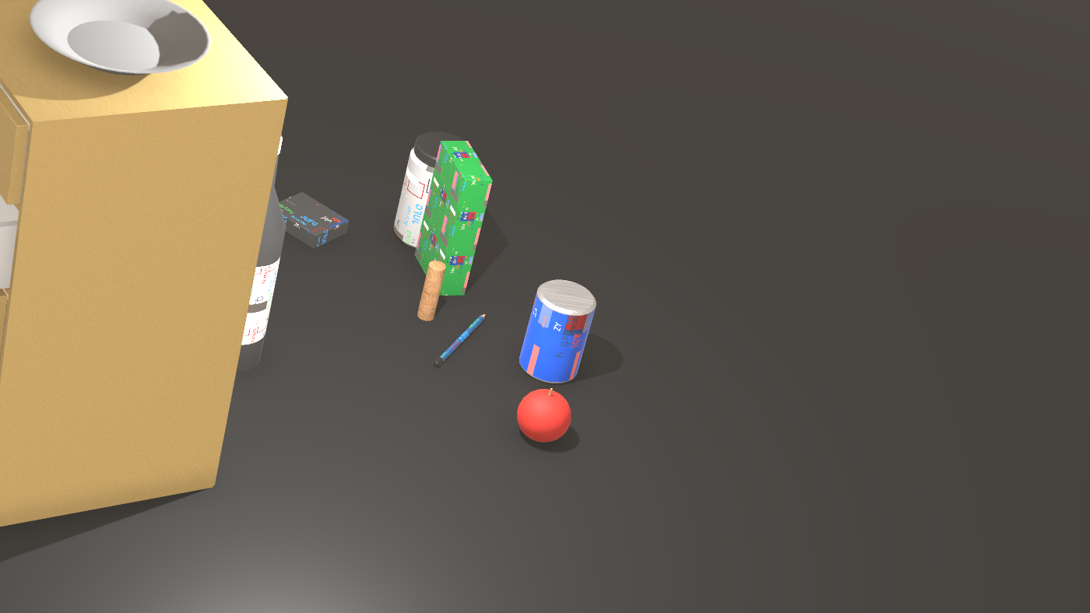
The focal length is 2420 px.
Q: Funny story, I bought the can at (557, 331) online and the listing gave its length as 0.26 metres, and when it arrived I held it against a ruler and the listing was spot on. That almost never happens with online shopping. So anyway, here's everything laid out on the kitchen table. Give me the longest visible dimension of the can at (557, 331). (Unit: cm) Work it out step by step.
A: Real size ≈ 26.0 cm (given)
Answer: 26.0 cm
